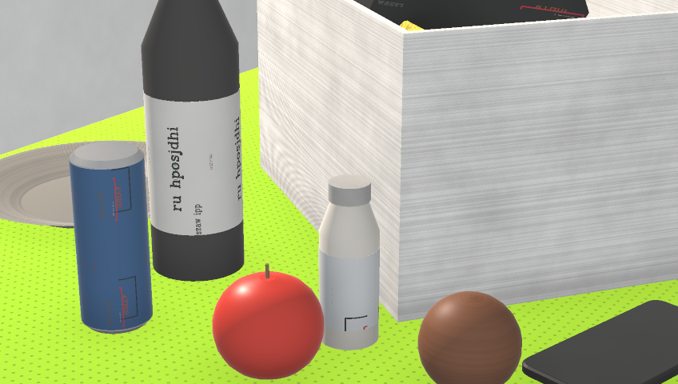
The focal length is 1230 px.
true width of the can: 5.2 centimetres
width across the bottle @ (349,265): 4.2 centimetres
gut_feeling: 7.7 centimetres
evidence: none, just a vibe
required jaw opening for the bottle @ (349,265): 4.2 centimetres
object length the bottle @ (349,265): 12.6 centimetres
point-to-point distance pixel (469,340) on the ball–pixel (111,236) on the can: 26.9 centimetres
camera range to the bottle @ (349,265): 86 centimetres
